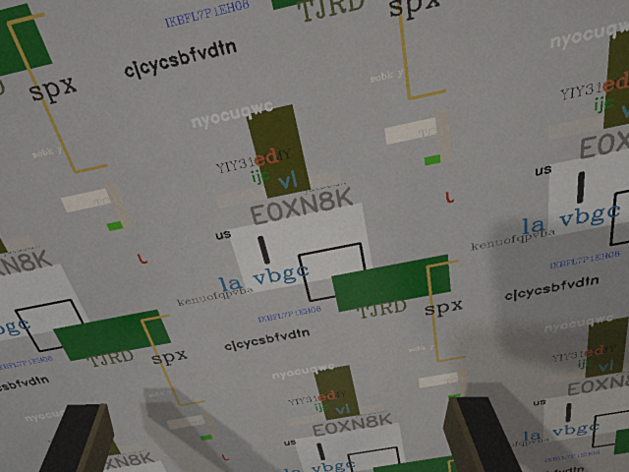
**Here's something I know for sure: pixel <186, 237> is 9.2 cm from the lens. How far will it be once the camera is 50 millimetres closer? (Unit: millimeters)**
42 millimetres

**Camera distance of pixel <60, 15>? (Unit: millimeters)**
73 millimetres

